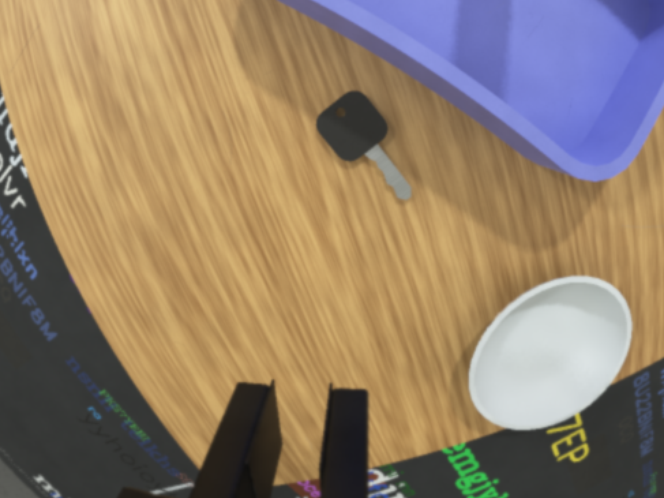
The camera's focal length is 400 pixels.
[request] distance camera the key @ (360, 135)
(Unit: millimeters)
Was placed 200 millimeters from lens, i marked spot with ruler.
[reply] 200
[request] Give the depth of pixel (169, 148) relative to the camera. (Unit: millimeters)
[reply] 212
